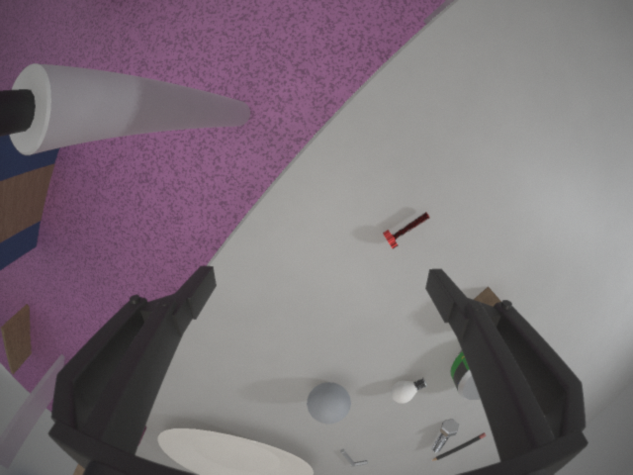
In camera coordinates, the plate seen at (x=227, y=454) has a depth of 0.36 m.
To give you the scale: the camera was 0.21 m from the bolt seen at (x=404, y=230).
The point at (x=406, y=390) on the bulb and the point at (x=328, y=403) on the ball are 0.09 m apart.
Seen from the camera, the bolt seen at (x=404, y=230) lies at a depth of 0.21 m.
